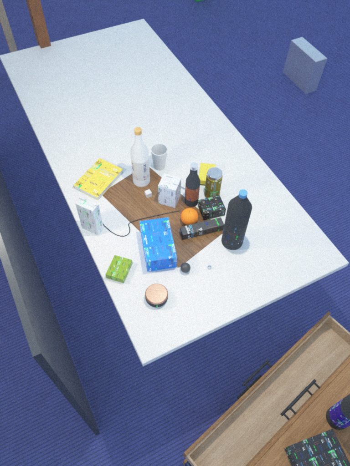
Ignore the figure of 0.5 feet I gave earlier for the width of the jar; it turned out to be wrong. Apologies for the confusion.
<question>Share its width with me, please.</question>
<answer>Approximately 0.2 feet.</answer>
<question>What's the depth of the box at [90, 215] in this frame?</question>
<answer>Approximately 5.4 feet.</answer>
